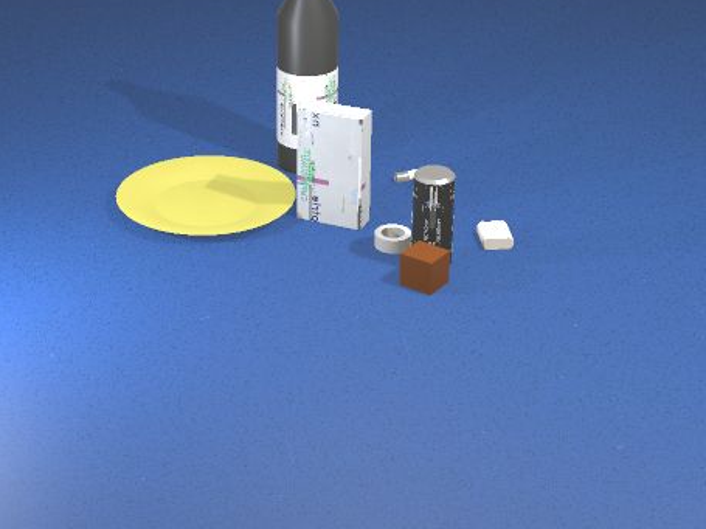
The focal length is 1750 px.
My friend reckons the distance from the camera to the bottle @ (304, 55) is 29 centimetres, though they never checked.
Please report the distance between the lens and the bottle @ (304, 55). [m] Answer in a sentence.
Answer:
The depth of the bottle @ (304, 55) is 2.47 metres.
